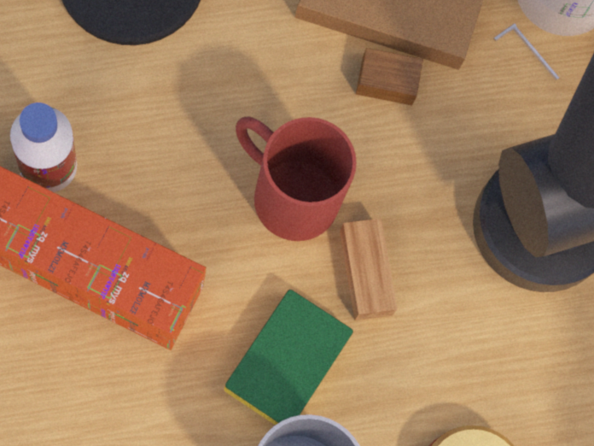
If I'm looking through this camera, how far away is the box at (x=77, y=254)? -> The depth is 118.2 cm.
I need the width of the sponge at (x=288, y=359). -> Maybe 6.5 cm.
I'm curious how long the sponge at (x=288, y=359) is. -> 10.2 cm or so.
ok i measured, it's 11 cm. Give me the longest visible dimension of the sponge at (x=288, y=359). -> It's 11 cm long.
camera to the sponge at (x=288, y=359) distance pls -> It's 130.1 cm away.
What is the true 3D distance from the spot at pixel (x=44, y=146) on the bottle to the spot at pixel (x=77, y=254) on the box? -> 9.8 cm
